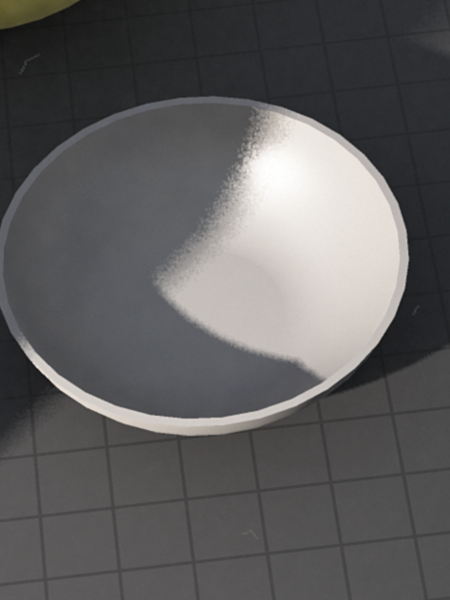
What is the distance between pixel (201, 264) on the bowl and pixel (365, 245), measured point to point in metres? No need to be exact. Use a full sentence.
From pixel (201, 264) on the bowl to pixel (365, 245) it is 0.06 m.
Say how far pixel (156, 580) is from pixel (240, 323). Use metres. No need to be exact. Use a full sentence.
The vector from pixel (156, 580) to pixel (240, 323) has a length of 0.1 m.
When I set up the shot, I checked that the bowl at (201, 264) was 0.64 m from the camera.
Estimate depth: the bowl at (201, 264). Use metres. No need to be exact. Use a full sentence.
The distance between the lens and the bowl at (201, 264) is 0.64 m.
